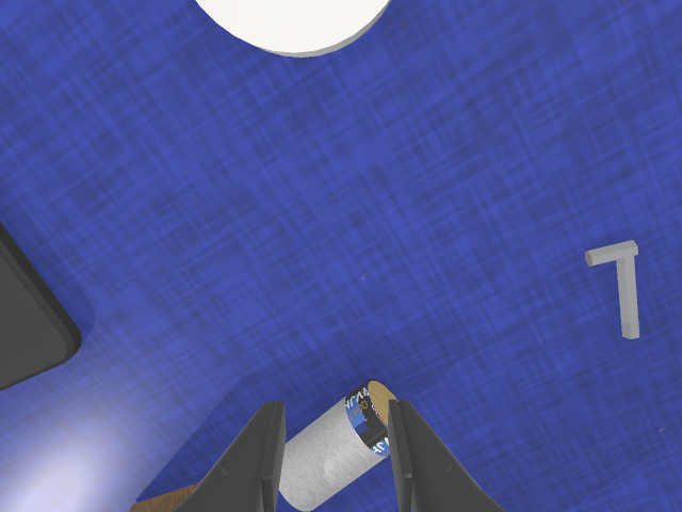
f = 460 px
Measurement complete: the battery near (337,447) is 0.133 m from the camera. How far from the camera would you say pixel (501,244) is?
0.132 m
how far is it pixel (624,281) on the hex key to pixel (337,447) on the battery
0.095 m
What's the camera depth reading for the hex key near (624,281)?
0.13 m
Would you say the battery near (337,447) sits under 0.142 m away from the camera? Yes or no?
yes
